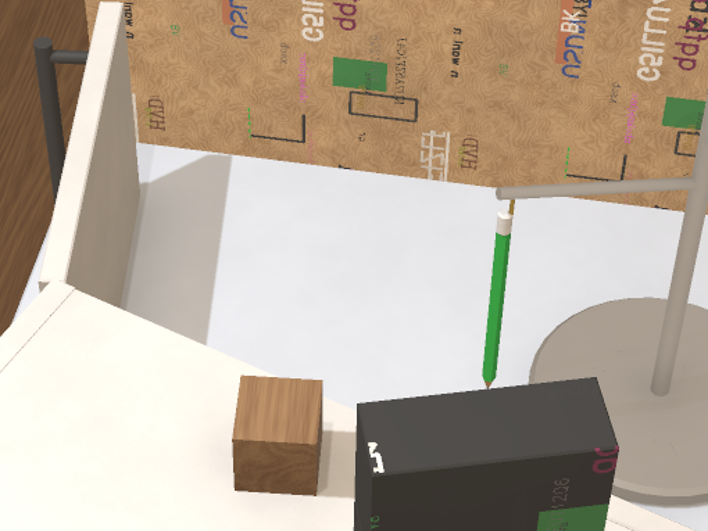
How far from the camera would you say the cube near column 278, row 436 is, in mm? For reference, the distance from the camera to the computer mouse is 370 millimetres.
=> 885 millimetres
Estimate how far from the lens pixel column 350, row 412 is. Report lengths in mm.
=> 944 millimetres
